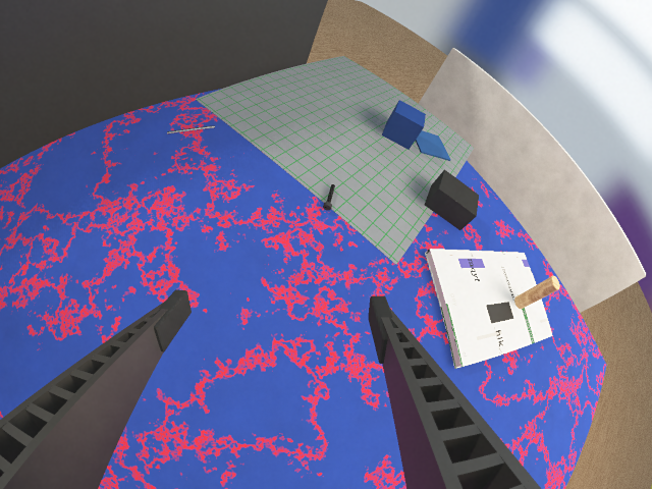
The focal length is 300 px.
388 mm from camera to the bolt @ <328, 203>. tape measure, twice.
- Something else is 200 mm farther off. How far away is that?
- That comes to 588 mm.
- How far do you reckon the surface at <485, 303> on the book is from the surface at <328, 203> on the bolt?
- 270 mm
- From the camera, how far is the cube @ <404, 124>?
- It's 499 mm away.
